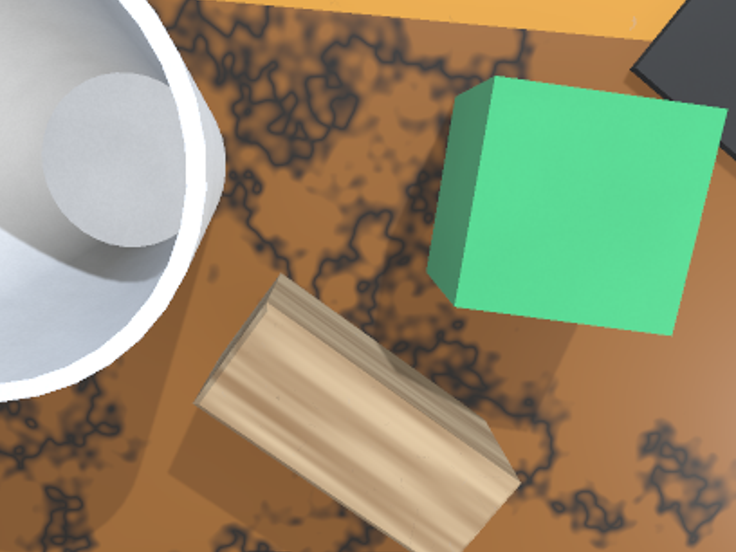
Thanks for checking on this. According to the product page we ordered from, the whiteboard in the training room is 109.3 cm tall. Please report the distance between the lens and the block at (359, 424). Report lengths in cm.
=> 16.2
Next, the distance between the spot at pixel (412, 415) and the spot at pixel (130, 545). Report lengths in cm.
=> 11.1
